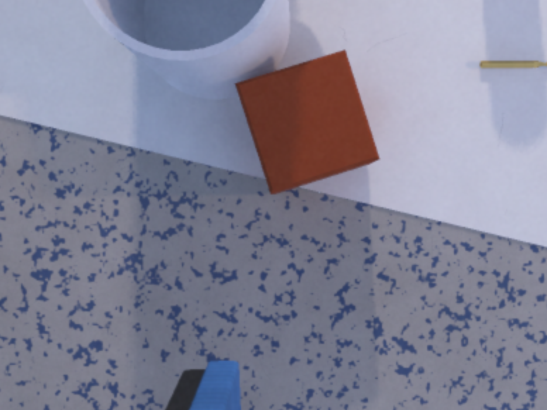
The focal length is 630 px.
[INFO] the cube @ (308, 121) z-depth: 23 cm
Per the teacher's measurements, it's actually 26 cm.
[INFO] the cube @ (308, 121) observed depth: 26 cm
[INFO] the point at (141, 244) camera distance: 31 cm
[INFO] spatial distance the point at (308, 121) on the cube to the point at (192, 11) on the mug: 9 cm
